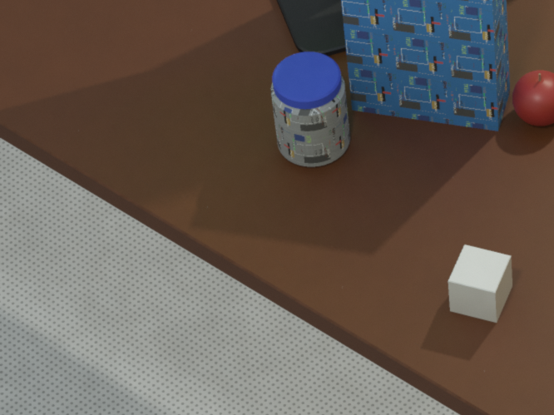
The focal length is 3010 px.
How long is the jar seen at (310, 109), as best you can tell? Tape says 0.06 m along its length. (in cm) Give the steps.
Physical size = 6.0 cm (your figure)
So the length is 6.0 cm.
